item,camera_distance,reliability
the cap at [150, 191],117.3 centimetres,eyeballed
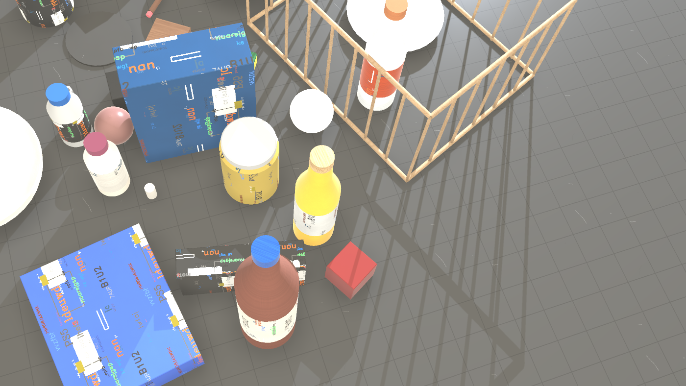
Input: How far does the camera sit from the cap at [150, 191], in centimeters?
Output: 109.6 centimetres
